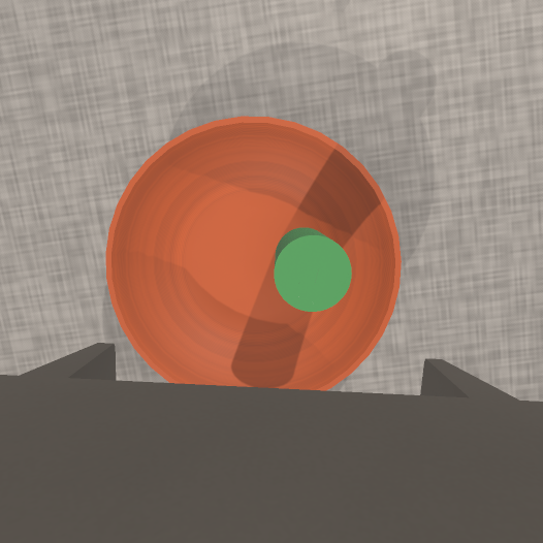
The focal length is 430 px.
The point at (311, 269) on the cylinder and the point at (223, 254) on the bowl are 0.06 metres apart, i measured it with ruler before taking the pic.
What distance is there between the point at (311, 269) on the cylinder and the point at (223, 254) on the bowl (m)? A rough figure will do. 0.06 metres
